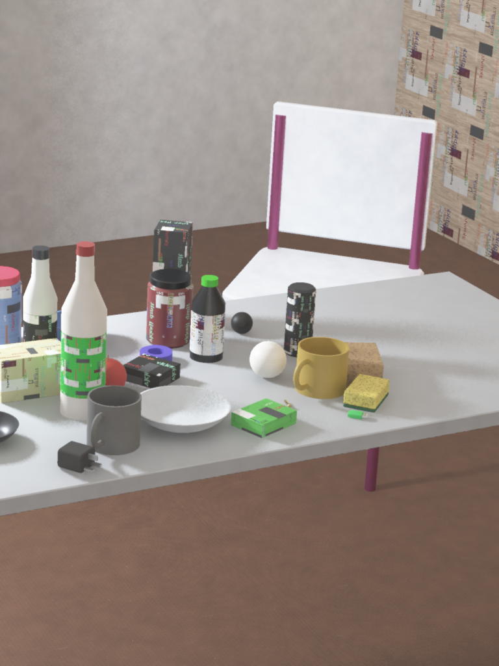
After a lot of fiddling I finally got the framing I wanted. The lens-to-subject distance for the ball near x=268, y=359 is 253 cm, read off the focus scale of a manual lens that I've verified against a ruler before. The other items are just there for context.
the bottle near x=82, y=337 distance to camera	234 cm
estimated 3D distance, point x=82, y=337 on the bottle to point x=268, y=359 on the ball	32 cm
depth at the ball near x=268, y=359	253 cm
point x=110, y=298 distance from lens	447 cm
